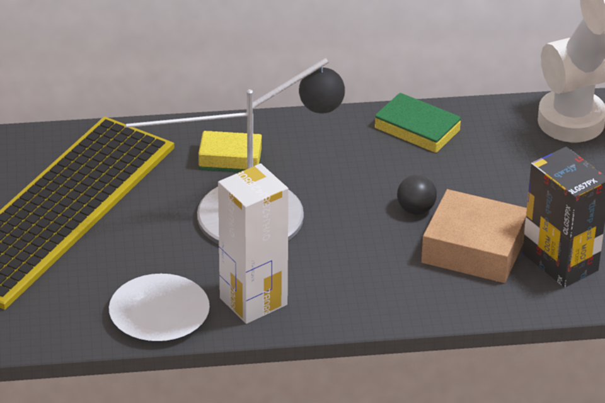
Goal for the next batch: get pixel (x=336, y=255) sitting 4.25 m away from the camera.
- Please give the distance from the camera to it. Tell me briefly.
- Pixel (x=336, y=255) sits about 3.16 m away.
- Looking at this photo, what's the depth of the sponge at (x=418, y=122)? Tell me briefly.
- Around 3.37 m.
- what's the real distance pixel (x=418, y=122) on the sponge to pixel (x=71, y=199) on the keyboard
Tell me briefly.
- About 0.55 m.
